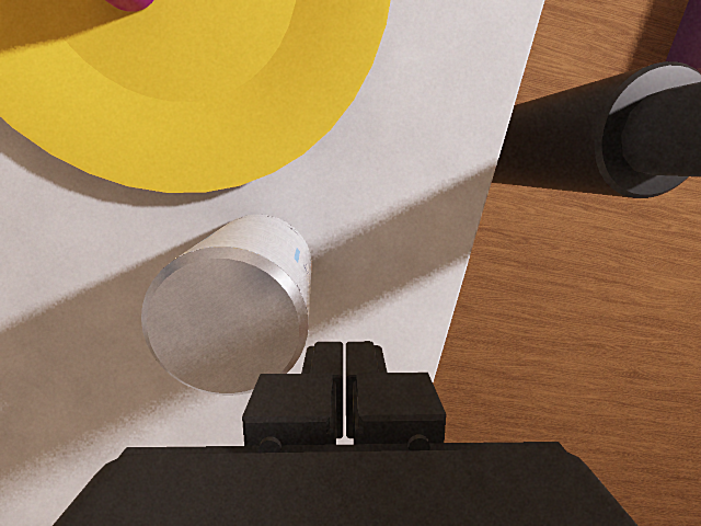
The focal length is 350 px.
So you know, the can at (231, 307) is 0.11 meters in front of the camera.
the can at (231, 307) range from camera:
0.11 meters
